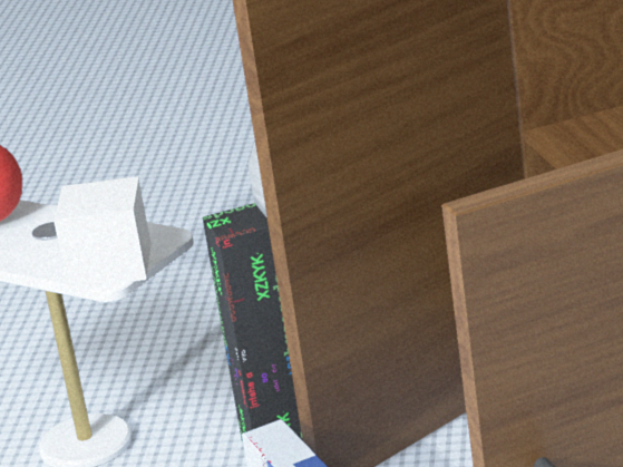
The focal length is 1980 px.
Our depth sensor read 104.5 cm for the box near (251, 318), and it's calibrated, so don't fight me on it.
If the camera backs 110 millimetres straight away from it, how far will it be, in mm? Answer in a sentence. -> It works out to 1155 millimetres.
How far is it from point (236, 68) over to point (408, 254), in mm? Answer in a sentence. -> The 3D distance between point (236, 68) and point (408, 254) comes to 610 millimetres.
